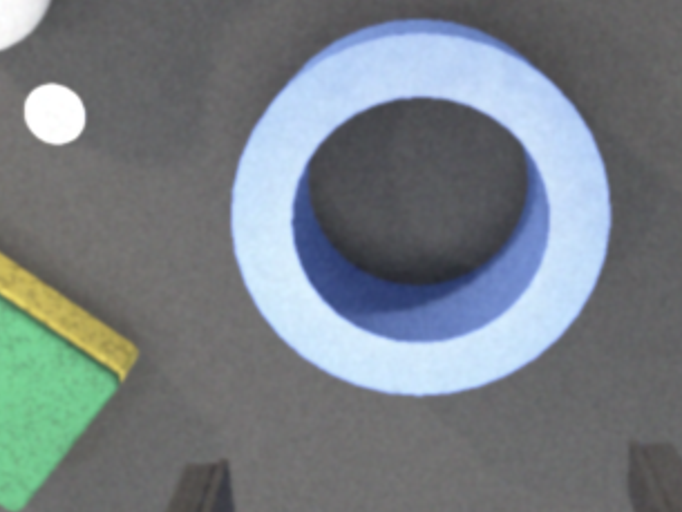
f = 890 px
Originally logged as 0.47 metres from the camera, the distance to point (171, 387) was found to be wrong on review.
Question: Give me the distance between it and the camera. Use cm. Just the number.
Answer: 33.9

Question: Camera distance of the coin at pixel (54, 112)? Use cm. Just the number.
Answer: 30.4

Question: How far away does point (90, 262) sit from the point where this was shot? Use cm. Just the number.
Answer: 32.4

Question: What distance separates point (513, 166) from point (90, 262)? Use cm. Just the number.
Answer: 15.2

